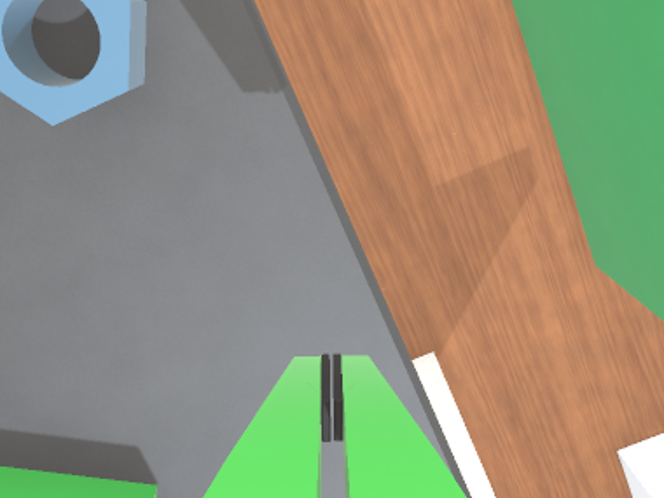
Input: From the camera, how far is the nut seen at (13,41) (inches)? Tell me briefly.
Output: 6.8 inches from the camera.
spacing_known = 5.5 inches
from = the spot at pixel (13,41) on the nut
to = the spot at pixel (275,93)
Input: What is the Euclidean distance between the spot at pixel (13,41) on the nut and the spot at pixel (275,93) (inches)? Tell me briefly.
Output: Straight line: 5.5 inches.
